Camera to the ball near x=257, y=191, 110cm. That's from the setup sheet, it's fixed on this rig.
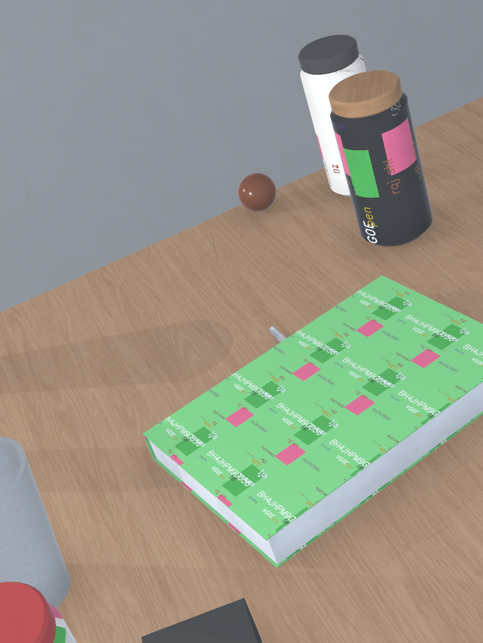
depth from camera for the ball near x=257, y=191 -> 110cm.
